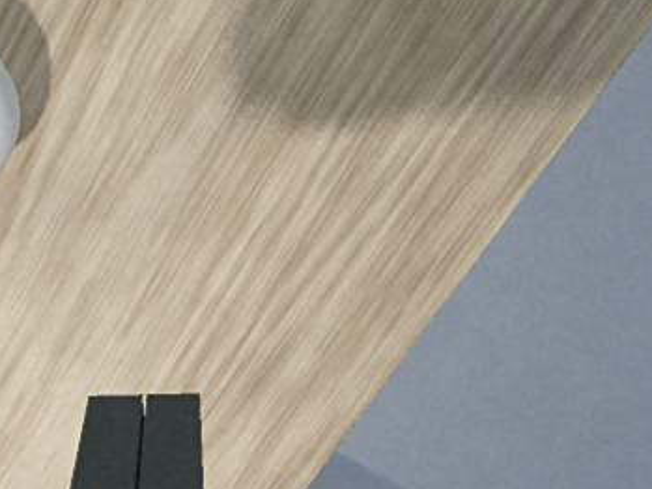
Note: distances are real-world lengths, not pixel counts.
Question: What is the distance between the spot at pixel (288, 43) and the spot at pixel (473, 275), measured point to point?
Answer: 952mm

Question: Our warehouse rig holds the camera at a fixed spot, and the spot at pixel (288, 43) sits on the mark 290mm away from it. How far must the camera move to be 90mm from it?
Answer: 200mm

